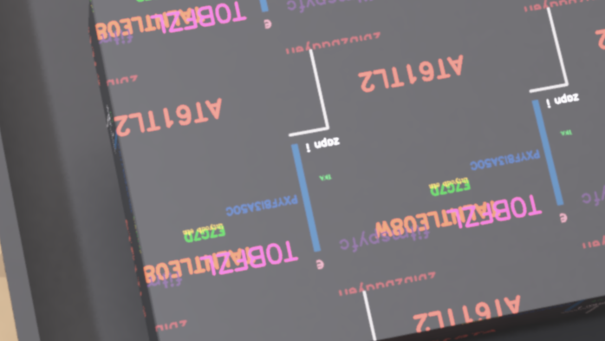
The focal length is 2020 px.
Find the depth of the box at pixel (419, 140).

~0.981 m

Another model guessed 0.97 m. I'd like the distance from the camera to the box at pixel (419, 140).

~0.981 m

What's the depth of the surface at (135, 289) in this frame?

~1.035 m

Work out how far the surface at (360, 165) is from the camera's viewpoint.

~0.975 m

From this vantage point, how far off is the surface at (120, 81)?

~0.971 m

